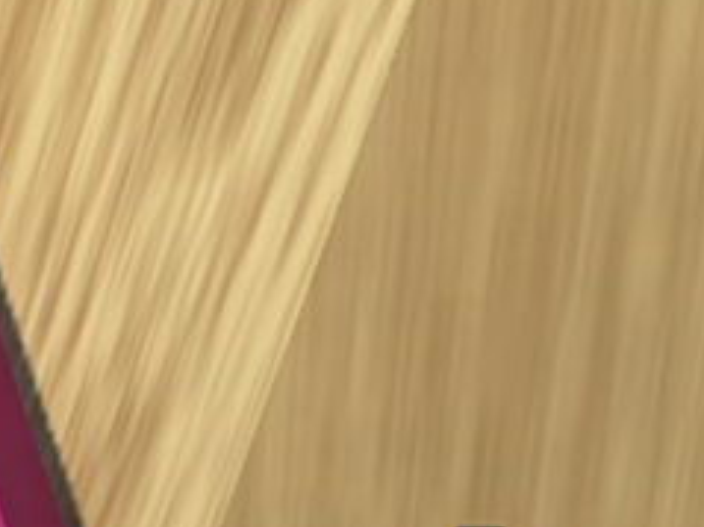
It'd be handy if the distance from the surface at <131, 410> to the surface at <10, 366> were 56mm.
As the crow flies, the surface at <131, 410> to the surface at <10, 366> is 35mm.
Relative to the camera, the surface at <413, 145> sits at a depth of 259mm.
